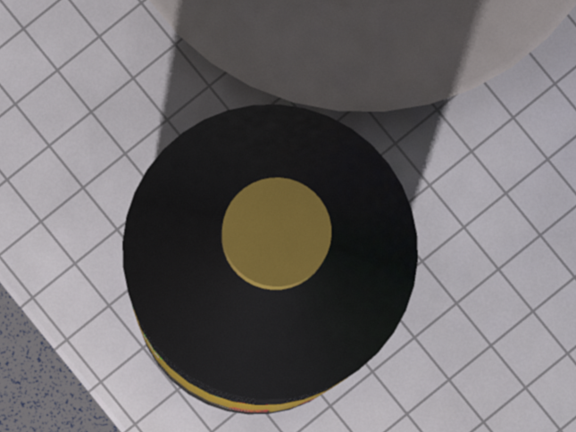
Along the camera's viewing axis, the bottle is 94.2 centimeters out.
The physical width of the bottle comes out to 8.7 centimeters.
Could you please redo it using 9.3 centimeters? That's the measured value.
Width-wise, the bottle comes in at 9.3 centimeters.
